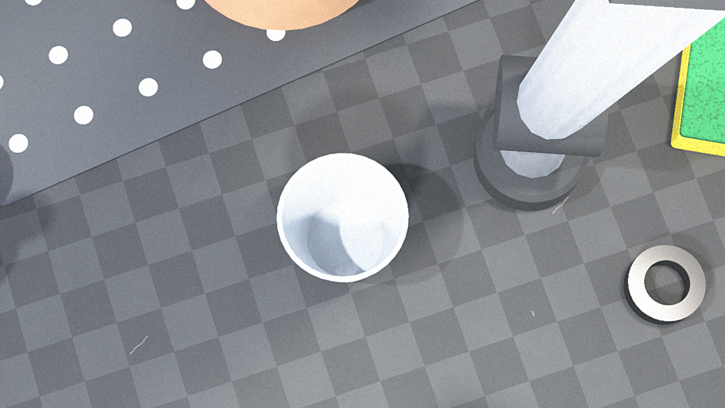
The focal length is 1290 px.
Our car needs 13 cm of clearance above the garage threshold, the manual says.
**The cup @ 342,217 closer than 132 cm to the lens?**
Yes

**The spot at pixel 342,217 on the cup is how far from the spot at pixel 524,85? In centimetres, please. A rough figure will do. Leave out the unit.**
23

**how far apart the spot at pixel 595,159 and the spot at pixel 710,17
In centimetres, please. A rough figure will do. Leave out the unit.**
53

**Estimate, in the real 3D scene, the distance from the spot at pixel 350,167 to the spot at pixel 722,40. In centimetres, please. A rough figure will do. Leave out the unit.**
28

